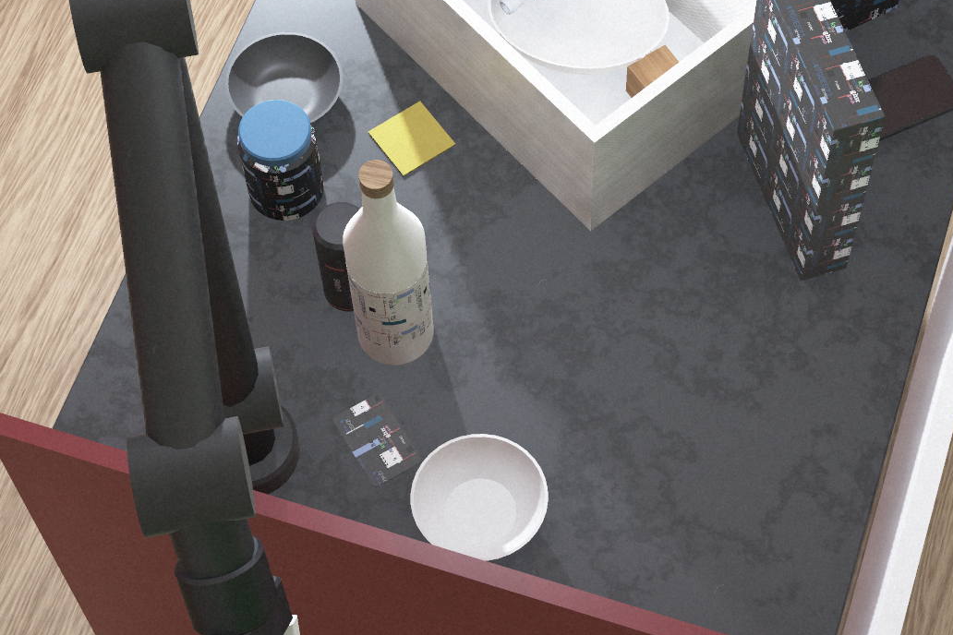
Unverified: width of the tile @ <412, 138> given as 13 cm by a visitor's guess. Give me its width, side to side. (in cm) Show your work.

Distance ≈ 228.0 cm
Endpoints: (386, 153), (437, 123)
Size in the image = √((437 - 386)² + (153 - 123)²) = 59 px
Focal length ≈ 2180 px
Actual size = distance × size in the image / focal length = 228.0 × 59 / 2180 = 6.2 cm
